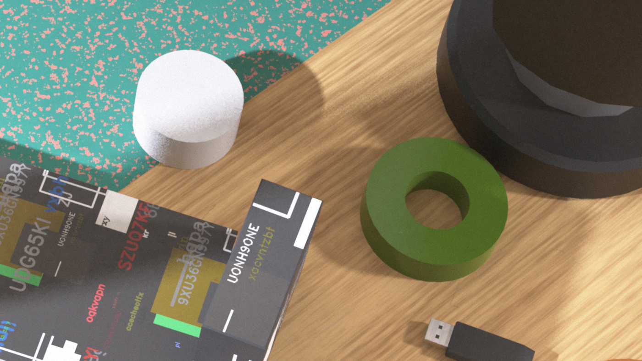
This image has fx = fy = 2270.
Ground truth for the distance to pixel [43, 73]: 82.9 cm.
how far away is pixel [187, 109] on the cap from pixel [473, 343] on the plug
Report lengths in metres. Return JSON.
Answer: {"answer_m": 0.131}
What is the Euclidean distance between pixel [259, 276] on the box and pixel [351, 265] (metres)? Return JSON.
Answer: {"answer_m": 0.079}
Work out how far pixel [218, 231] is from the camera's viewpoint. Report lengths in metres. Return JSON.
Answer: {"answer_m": 0.79}
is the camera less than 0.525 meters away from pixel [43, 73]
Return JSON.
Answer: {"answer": false}
